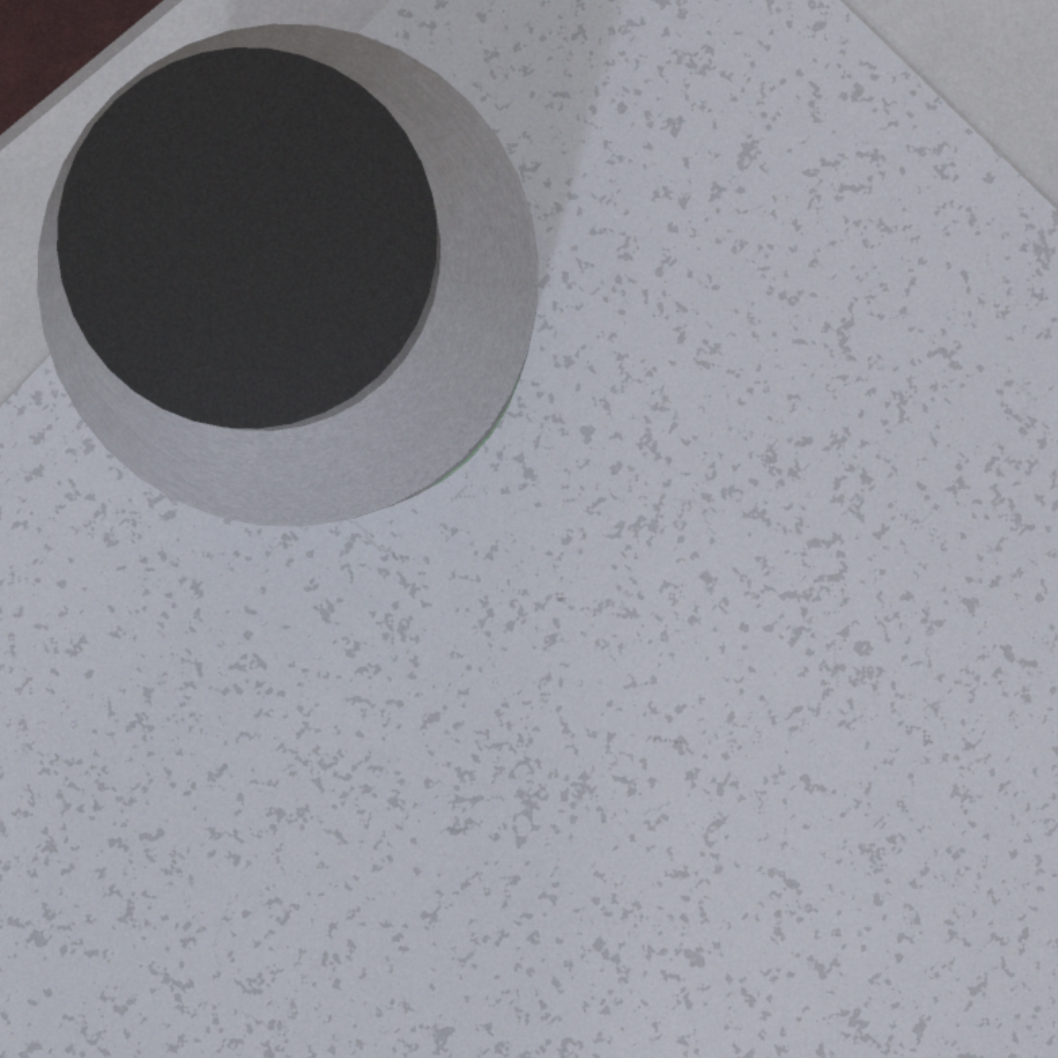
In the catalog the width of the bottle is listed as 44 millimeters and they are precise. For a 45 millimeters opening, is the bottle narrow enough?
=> yep
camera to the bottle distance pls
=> 194 millimeters
